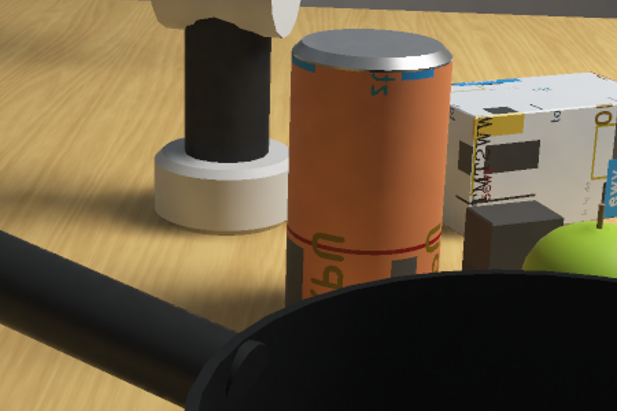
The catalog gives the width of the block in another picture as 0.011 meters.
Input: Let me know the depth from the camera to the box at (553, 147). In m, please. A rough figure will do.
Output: 0.64 meters
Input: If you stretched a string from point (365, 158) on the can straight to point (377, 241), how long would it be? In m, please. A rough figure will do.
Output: 0.04 meters
